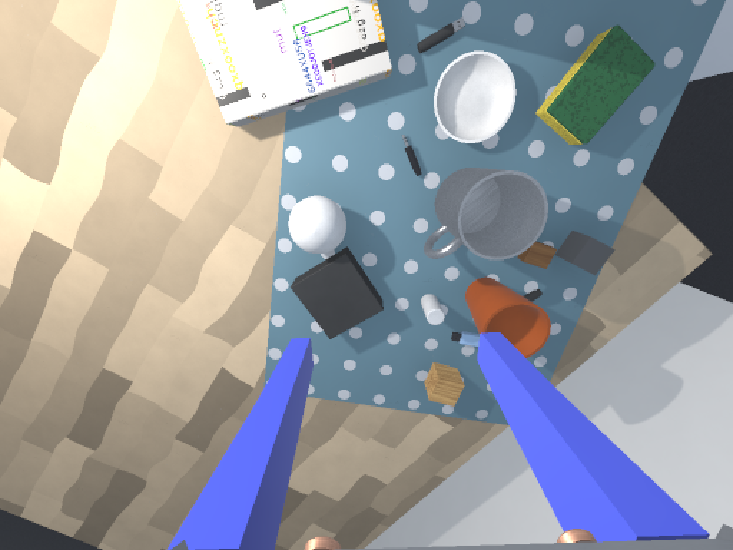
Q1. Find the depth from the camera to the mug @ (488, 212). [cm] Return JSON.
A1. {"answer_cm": 39.2}

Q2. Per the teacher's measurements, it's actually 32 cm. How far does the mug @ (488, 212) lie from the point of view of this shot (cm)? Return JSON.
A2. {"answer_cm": 32}

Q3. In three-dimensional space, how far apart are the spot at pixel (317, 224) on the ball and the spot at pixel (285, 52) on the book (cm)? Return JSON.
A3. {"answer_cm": 13.8}

